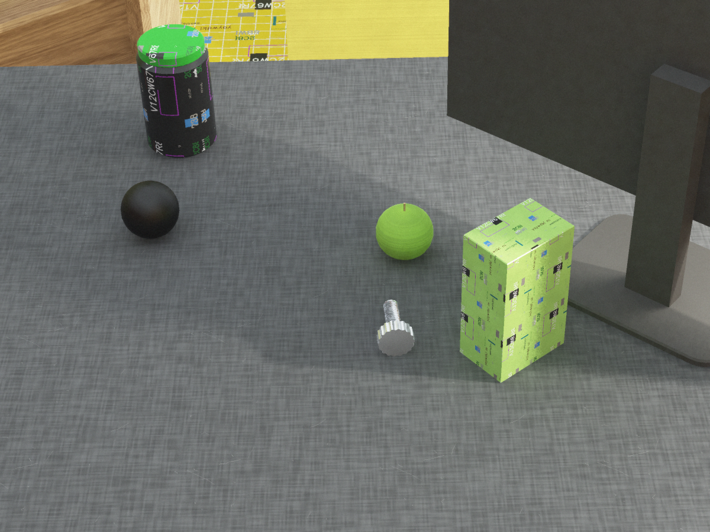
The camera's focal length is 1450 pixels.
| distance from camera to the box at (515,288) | 1.41 metres |
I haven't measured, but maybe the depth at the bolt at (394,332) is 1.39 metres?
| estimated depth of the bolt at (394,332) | 1.49 metres |
